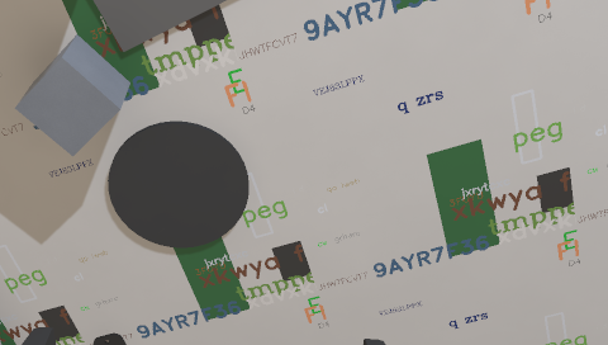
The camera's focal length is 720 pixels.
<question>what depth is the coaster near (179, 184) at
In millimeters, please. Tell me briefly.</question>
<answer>About 460 mm from the camera.</answer>
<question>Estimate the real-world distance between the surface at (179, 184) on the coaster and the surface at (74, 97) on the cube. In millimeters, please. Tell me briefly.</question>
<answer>Just about 99 mm.</answer>
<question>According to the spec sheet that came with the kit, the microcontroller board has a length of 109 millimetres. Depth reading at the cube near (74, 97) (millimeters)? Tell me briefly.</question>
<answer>It's 388 mm away.</answer>
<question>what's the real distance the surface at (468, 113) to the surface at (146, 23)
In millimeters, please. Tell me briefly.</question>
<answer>That's roughly 202 mm.</answer>
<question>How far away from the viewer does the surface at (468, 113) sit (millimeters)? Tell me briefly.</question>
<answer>The surface at (468, 113) sits about 458 mm away.</answer>
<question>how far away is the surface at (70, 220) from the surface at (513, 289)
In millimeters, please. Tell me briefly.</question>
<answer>It's about 313 mm.</answer>
